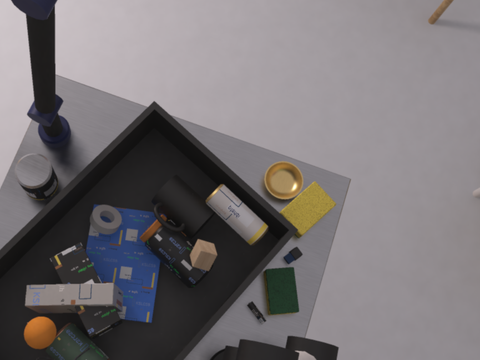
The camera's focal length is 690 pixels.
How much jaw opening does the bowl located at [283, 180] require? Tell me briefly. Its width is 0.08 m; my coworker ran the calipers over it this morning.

0.08 m wide.

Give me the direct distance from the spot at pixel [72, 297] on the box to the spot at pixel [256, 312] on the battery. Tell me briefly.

I get 0.36 m.

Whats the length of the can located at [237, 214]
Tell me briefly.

0.13 m end to end.

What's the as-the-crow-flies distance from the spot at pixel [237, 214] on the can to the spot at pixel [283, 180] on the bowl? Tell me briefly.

I get 0.19 m.

